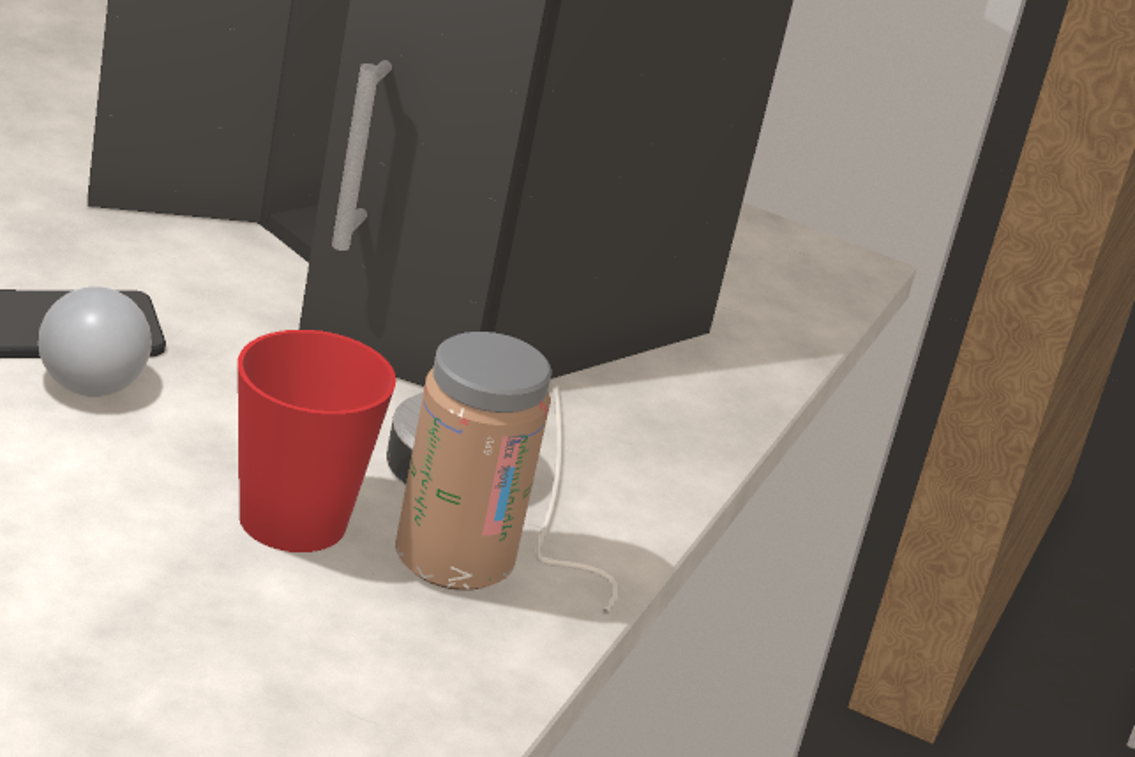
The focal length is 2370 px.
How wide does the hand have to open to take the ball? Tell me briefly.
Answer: The ball: about 0.06 m.
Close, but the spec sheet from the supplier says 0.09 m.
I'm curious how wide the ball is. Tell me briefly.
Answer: I'll go with the given 0.09 m.
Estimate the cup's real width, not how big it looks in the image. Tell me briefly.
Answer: 0.11 m
